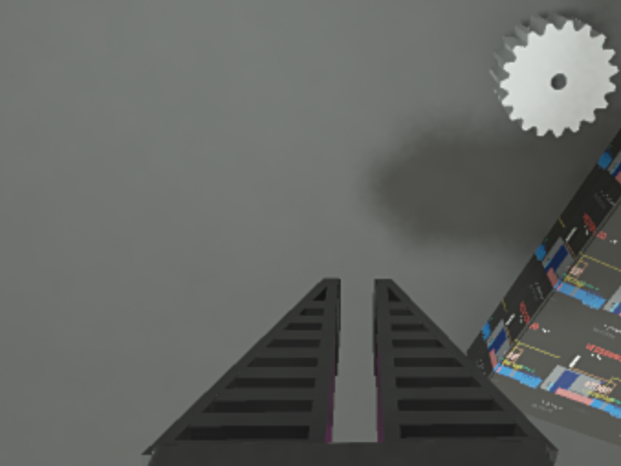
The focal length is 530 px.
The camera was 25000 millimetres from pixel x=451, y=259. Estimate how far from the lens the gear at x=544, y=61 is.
Approximately 174 millimetres.
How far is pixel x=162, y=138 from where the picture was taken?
Roughly 233 millimetres.
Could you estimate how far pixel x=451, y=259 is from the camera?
That 25000 millimetres doesn't fit this picture. I'd estimate 246 millimetres.
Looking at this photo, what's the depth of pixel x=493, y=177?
That's 221 millimetres.
